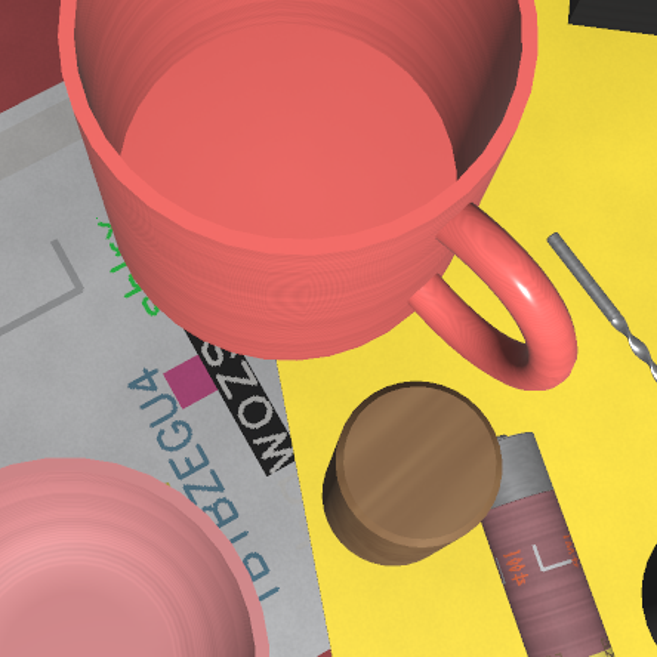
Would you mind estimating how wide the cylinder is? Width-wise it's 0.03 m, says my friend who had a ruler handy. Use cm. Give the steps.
Physical size ≈ 3.0 cm, as given
No estimate is needed, so the answer is 3.0 cm.
